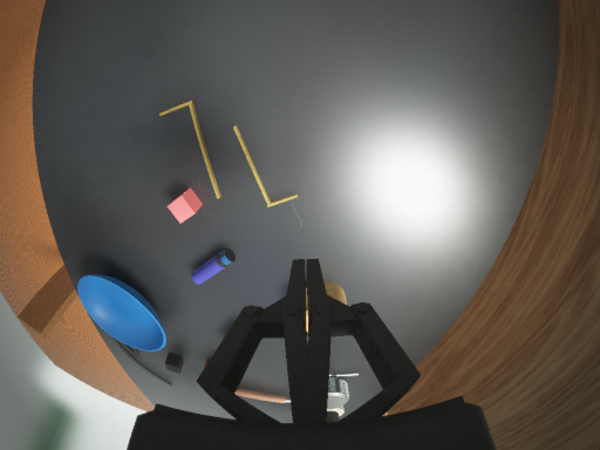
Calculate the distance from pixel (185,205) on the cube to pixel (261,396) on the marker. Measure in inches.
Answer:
about 14.5 inches
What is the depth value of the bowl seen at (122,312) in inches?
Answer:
about 10.3 inches
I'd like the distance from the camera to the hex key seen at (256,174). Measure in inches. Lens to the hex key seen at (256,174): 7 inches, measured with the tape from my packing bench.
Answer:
7 inches
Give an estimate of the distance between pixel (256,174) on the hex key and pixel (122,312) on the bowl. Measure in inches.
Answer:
about 11.1 inches
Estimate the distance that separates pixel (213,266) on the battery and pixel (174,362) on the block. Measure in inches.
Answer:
about 8.9 inches
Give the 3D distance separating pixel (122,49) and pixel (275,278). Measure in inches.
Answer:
about 10 inches
